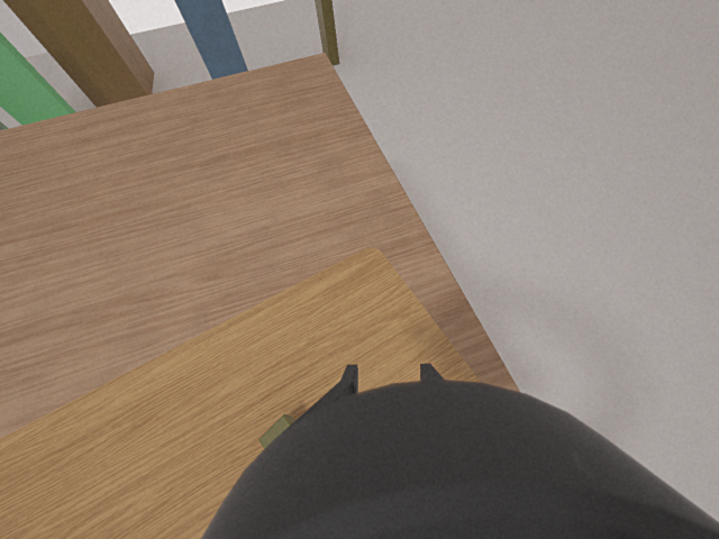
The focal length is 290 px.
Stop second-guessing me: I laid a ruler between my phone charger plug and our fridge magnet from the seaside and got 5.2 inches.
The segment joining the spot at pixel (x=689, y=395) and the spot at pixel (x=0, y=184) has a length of 77 inches.
